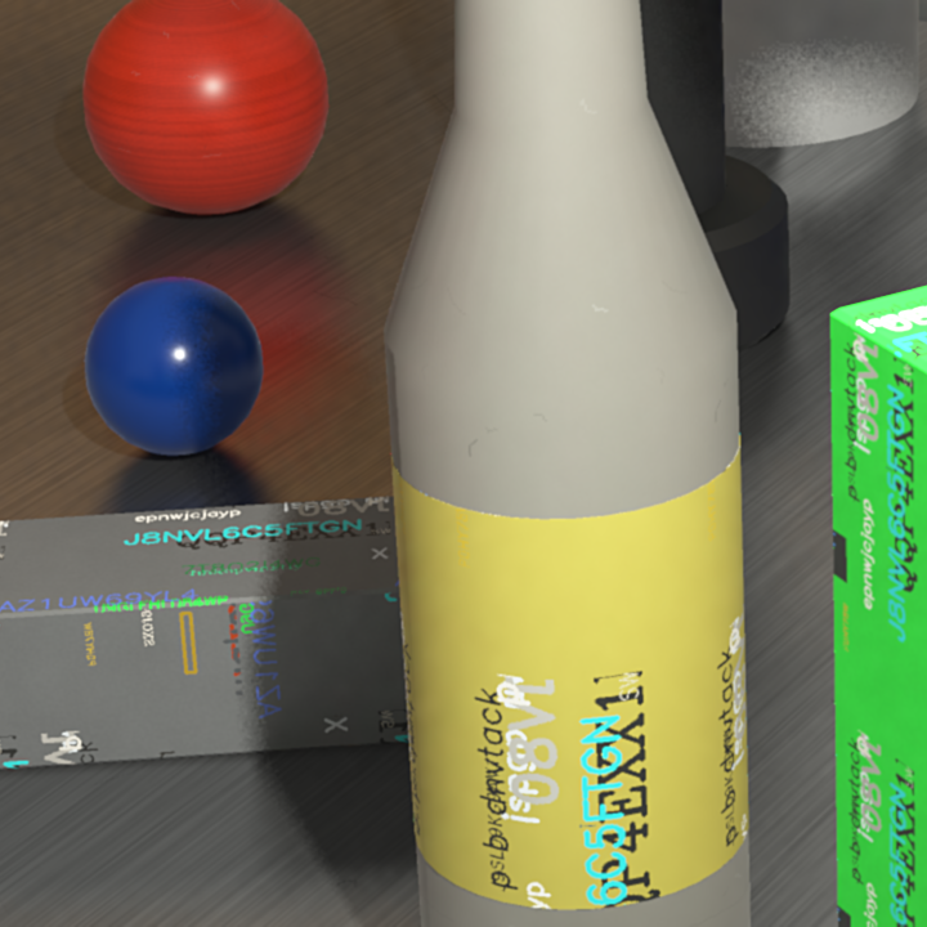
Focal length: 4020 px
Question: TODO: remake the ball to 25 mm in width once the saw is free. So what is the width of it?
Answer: About 42 mm across.

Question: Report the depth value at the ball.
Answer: Estimated at 946 mm.

